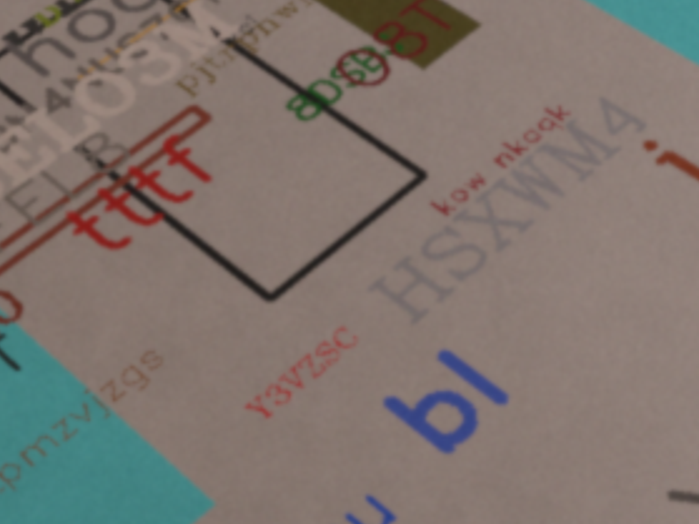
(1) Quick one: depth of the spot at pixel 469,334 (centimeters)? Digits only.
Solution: 16.9
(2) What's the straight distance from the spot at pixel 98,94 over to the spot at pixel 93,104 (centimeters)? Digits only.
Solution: 0.2
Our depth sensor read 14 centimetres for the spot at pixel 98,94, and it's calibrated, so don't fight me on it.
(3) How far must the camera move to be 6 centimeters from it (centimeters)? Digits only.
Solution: 8
